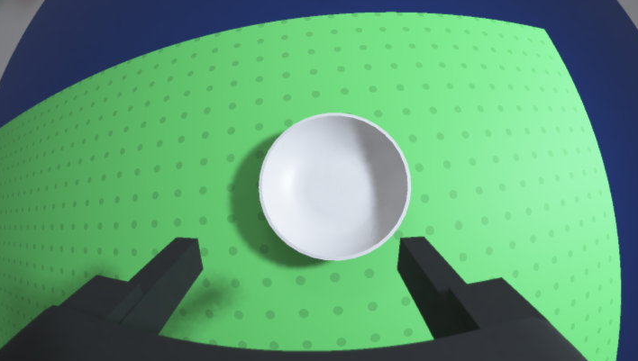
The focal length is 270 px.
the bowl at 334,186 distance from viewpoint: 26.5 cm.
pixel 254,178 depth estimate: 27.6 cm.
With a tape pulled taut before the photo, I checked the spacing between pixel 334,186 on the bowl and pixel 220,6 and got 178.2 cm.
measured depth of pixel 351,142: 26.9 cm.
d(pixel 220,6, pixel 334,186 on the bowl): 178.2 cm.
